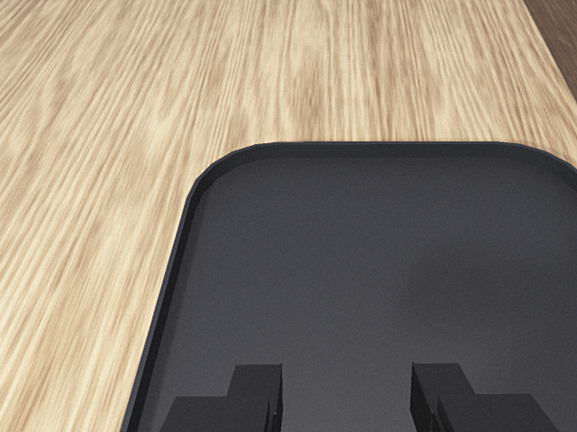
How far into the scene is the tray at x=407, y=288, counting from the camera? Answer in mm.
271 millimetres
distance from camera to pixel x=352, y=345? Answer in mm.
252 millimetres
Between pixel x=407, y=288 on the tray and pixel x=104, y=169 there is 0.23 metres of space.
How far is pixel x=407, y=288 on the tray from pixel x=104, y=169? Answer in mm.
230 millimetres
